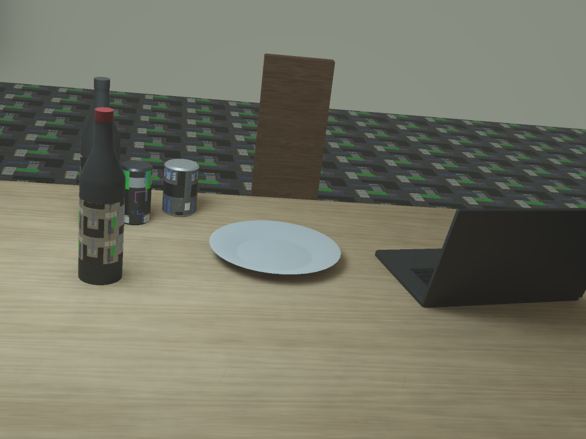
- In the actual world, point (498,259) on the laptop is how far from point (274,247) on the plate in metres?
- It comes to 0.4 meters.
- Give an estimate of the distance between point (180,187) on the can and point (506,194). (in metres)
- Looks like 3.4 meters.
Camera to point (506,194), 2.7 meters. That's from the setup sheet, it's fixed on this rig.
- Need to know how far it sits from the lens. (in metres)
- That's 2.7 meters.
